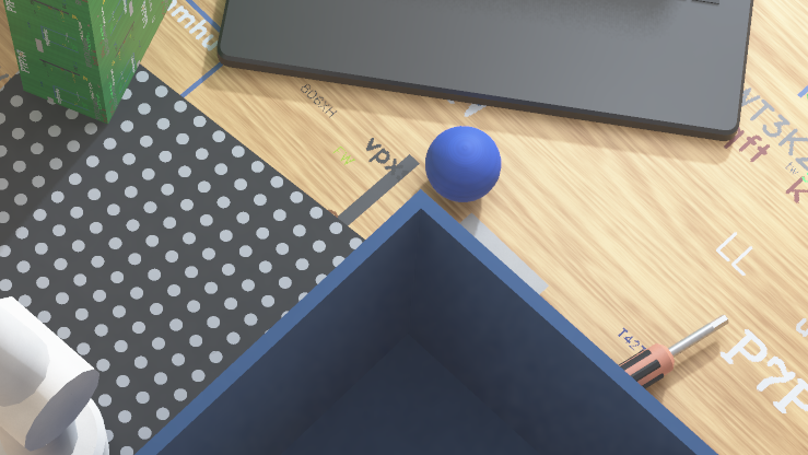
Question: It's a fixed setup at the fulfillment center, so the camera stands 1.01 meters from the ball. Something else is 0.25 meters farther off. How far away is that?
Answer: 1.26 meters

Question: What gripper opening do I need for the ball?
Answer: 0.03 meters

